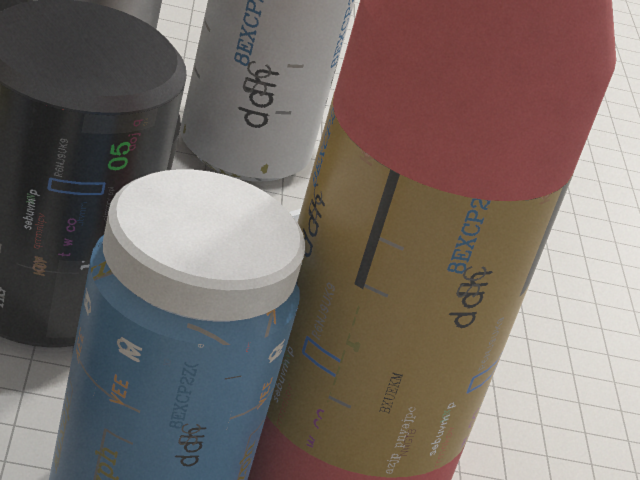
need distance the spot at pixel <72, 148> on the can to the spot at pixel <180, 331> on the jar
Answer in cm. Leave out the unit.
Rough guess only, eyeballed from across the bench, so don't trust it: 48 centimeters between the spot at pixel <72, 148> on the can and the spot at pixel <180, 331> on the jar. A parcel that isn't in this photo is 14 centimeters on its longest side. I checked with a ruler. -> 10.6
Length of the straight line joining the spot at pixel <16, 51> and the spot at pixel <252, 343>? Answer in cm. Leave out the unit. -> 14.7
